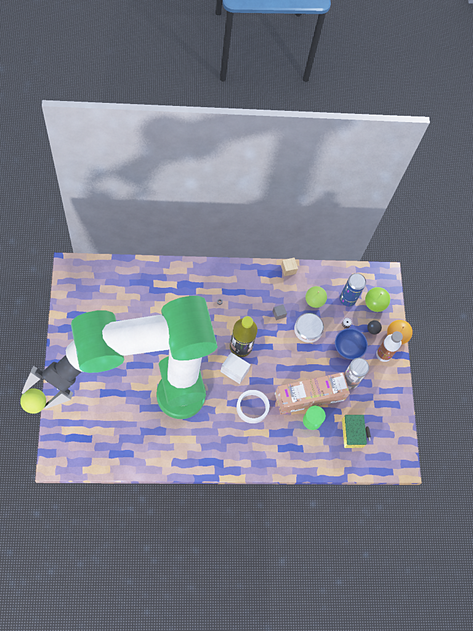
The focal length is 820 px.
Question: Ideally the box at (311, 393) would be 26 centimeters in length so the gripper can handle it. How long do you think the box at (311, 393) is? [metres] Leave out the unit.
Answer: 0.2

